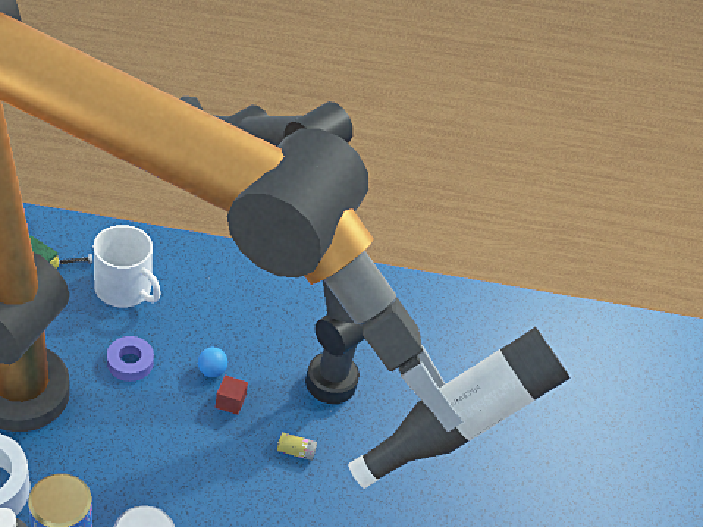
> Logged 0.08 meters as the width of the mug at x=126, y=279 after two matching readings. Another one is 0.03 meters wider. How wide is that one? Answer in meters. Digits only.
0.11
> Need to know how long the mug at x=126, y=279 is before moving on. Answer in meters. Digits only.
0.11
